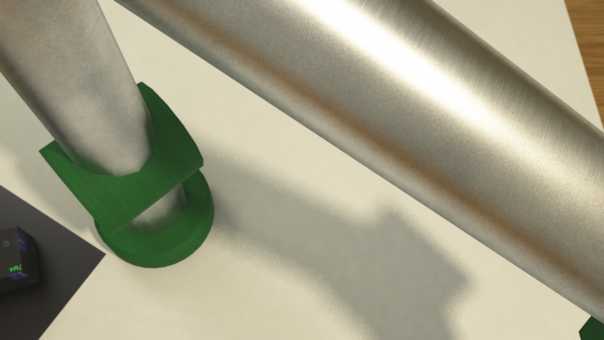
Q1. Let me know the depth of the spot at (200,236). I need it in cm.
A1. 52.3 centimeters

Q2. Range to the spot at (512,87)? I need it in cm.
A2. 19.4 centimeters

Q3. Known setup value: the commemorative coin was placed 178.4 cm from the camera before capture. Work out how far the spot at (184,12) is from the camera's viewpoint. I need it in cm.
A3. 17.7 centimeters

